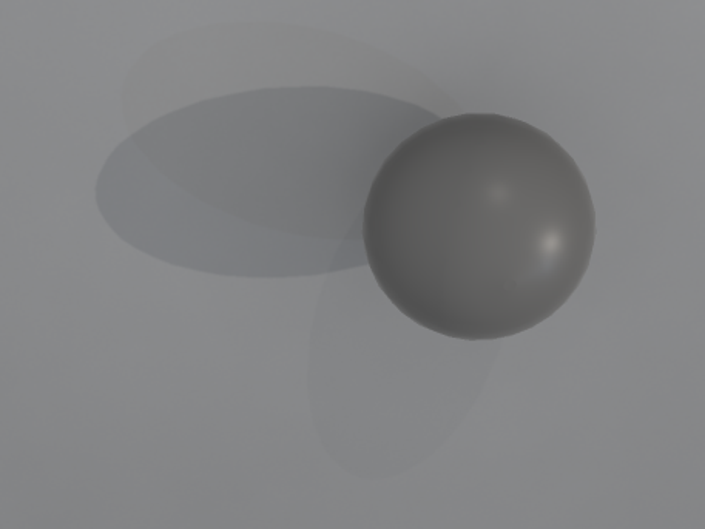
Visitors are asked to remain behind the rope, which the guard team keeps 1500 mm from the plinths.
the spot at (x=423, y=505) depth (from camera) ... 241 mm
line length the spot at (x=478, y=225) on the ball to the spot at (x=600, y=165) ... 51 mm
